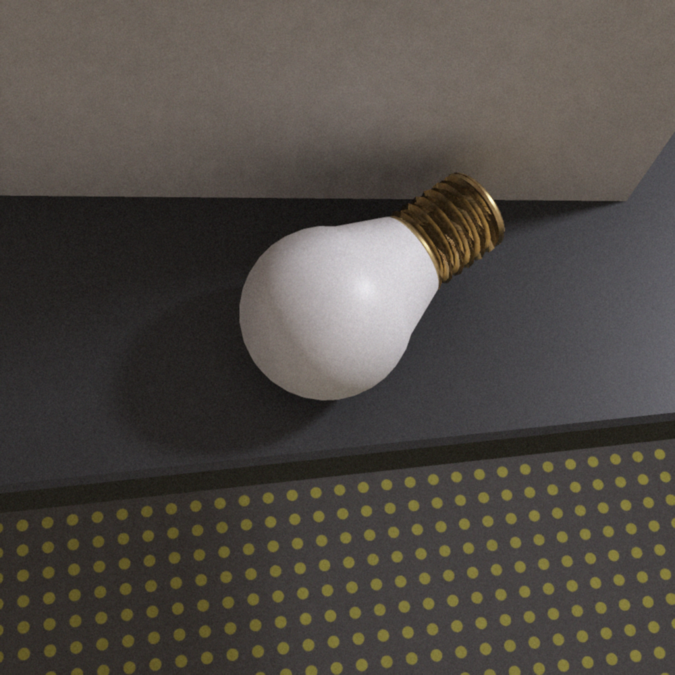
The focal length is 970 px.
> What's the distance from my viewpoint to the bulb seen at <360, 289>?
248 mm
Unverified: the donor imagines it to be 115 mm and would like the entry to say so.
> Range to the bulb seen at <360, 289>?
248 mm
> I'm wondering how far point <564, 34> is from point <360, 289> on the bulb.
80 mm
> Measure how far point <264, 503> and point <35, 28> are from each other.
953 mm
